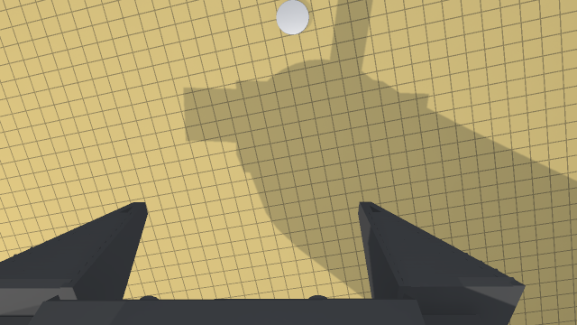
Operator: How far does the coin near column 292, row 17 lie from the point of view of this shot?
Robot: 24 cm.
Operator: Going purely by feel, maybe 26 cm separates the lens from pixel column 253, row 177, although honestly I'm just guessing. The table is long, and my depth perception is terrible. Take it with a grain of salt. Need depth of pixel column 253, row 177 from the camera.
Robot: 26.9 cm.
